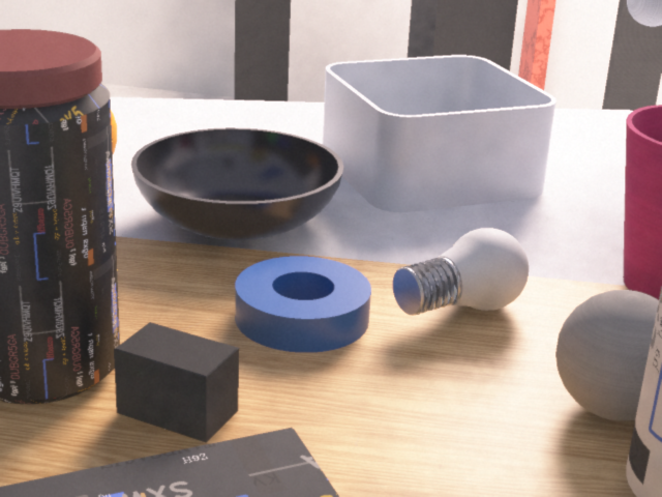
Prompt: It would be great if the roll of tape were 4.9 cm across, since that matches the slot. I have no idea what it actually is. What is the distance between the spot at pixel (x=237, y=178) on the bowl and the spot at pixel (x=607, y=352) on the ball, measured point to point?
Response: Estimated: 31.7 cm.

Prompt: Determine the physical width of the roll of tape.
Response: Roughly 6.7 cm.

